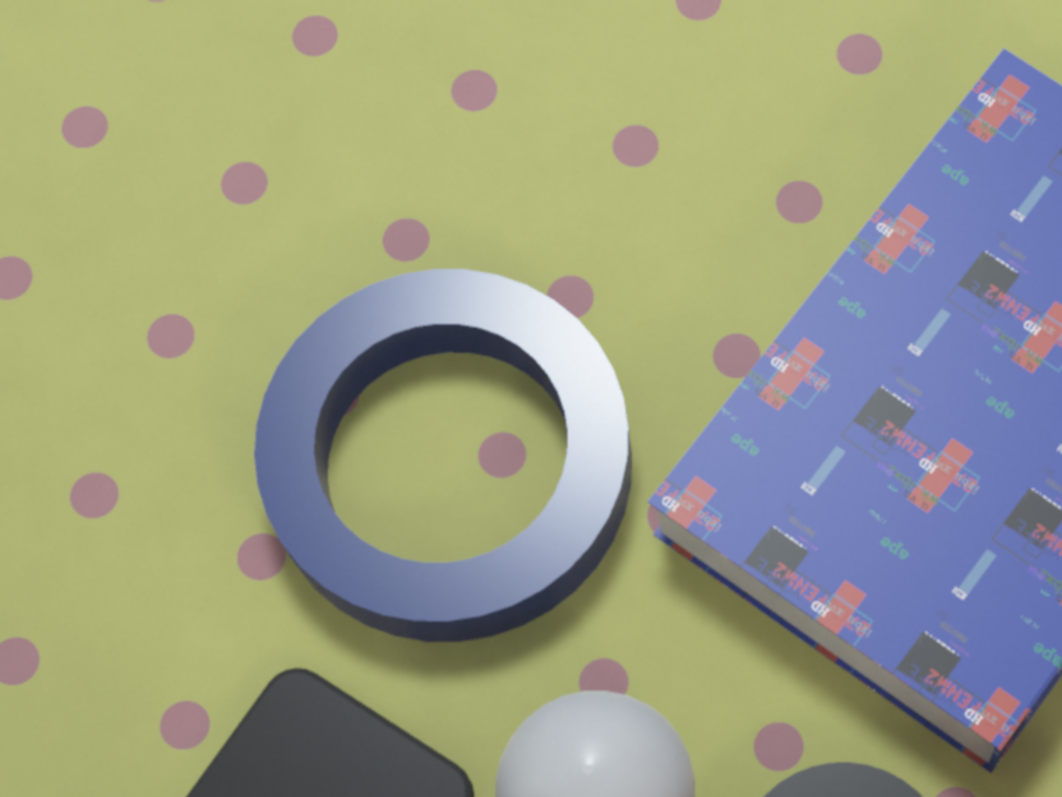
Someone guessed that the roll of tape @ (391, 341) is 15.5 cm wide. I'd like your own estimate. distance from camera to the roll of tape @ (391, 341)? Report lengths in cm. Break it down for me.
Physical size ≈ 11.1 cm
Edges: (280, 538), (613, 371)
Size in pixels = √((613 − 280)² + (538 − 371)²) = 373 px
Focal length ≈ 2490 px
Depth = focal length × physical size / size in pixels = 2490 × 11.1 / 373 = 74.1 cm
